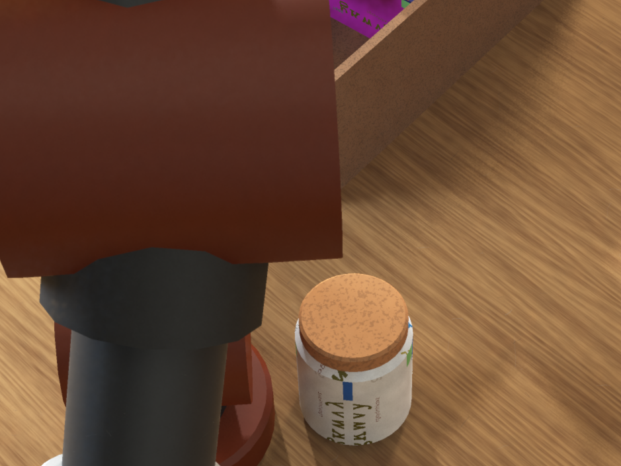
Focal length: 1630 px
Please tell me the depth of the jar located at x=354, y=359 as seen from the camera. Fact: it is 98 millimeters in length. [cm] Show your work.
Physical span = 9.8 cm (as stated)
Edge pixels: (354, 273), (354, 445)
Span in pixels = 445 − 273 = 172 px
Depth = focal length × physical span ÷ span in pixels = 1630 × 9.8 ÷ 172 = 92.9 cm
